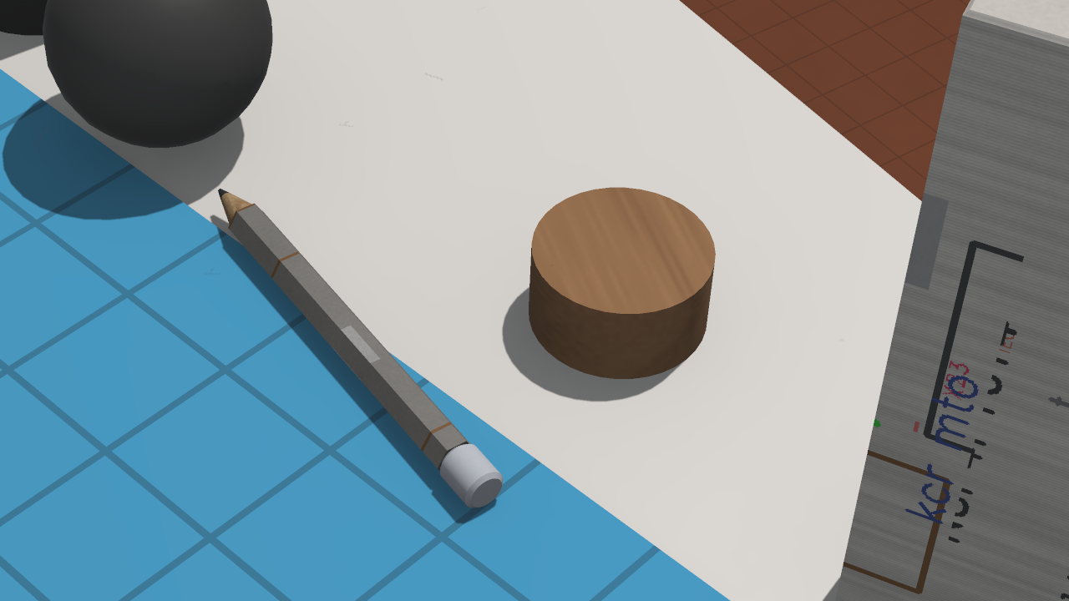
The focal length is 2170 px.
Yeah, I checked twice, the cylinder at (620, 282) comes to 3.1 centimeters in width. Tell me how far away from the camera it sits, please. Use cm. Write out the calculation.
True span ≈ 3.1 cm (as stated)
Edge pixels: (529, 279), (710, 287)
Apparent span = √((710 − 529)² + (287 − 279)²) = 181 px
Depth = focal length × true span ÷ apparent span = 2170 × 3.1 ÷ 181 = 37.2 cm
